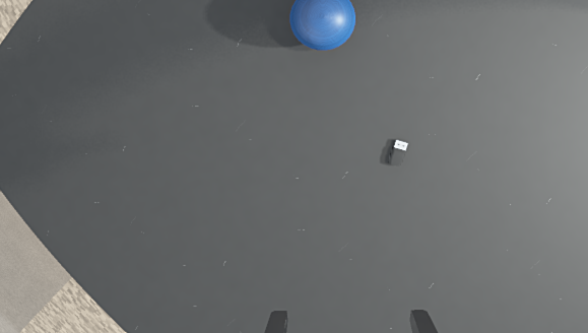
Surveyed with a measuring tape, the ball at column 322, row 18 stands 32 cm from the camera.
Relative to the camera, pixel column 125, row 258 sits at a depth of 45.6 cm.
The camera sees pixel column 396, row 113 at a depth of 39.2 cm.
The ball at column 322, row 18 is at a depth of 32 cm.
